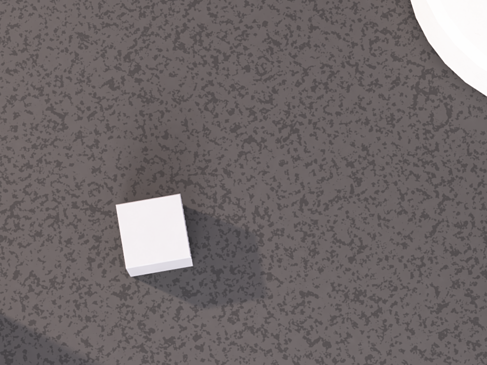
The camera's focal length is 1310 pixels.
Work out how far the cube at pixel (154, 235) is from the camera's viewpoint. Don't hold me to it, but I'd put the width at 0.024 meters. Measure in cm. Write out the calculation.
Actual span ≈ 2.7 cm
Edge pixels: (121, 240), (186, 229)
Span in pixels = √((186 - 121)² + (240 - 229)²) = 66 px
Depth = focal length · actual span / span in pixels = 1310 · 2.7 / 66 = 53.6 cm
